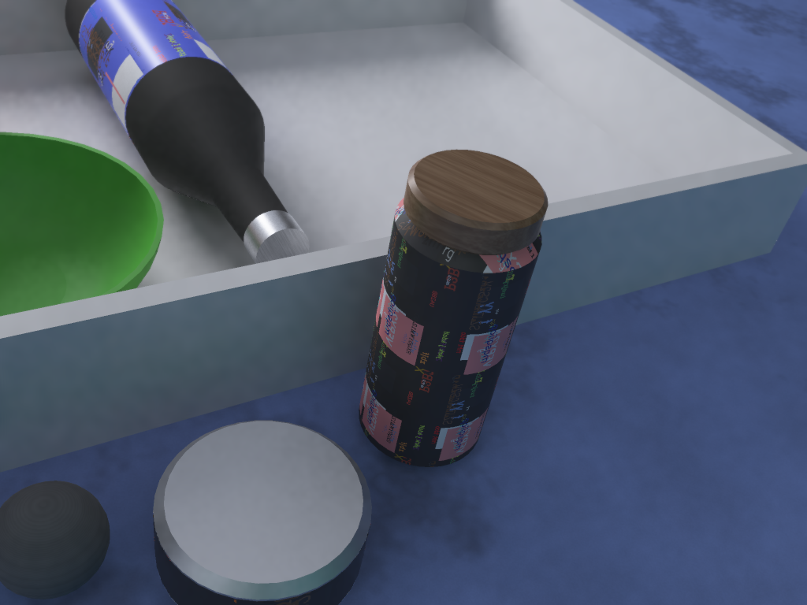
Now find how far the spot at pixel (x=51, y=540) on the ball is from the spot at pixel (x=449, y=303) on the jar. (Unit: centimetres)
16.8
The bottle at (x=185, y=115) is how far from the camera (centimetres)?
47.9
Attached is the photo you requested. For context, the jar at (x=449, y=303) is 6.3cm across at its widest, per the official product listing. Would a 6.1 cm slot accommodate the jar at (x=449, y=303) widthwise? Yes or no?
No.
